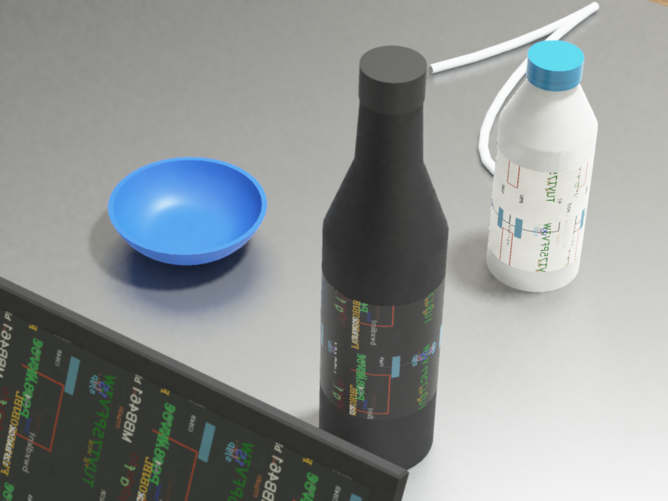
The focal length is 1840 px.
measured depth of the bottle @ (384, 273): 853 mm
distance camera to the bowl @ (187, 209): 1099 mm
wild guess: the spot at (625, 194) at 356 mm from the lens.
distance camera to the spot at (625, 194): 1124 mm
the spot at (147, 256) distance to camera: 1050 mm
